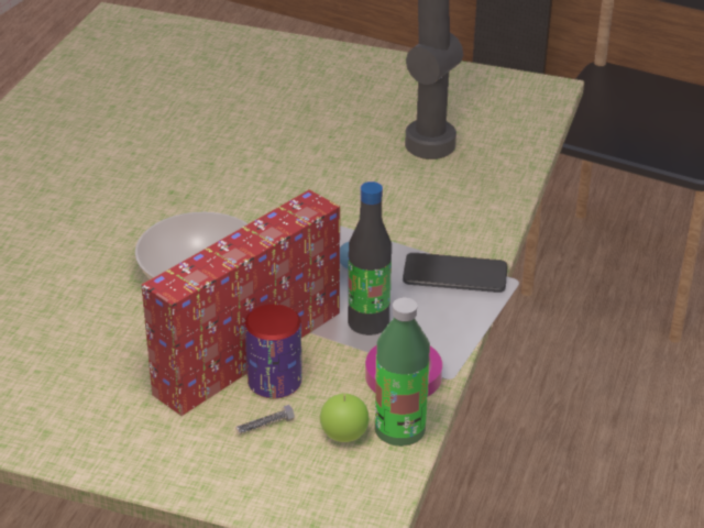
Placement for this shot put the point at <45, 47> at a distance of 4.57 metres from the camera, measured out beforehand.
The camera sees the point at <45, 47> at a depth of 4.57 metres.
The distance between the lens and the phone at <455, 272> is 2.15 metres.
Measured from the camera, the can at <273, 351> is 1.88 metres away.
